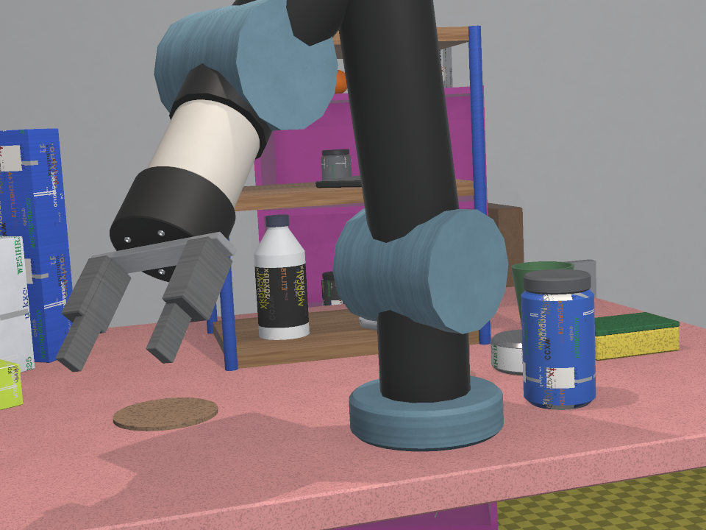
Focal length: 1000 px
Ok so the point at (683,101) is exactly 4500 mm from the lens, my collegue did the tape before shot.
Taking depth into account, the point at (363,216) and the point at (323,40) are 164 mm apart.
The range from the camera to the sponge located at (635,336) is 1136 mm.
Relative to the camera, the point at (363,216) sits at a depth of 899 mm.
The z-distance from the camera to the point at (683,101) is 4500 mm.
